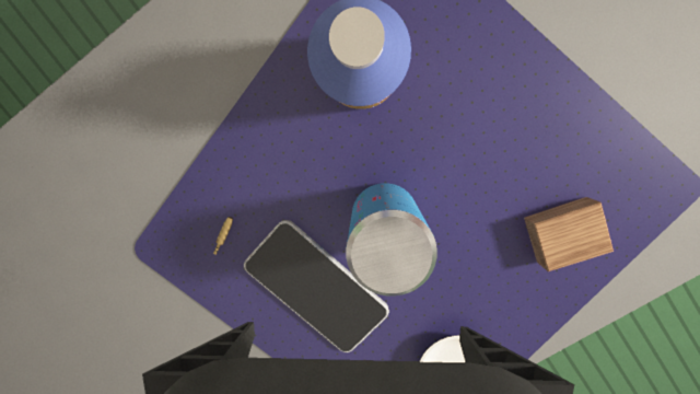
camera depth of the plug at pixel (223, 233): 15.7 inches
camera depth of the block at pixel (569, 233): 14.3 inches
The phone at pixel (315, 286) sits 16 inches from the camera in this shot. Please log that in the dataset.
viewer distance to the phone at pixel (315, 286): 16 inches
